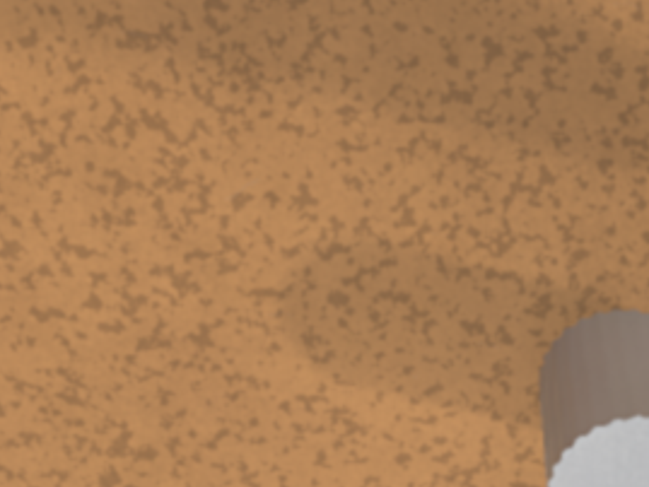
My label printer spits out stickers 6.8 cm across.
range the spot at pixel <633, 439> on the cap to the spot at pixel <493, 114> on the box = 3.9 cm
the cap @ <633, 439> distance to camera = 12.8 cm
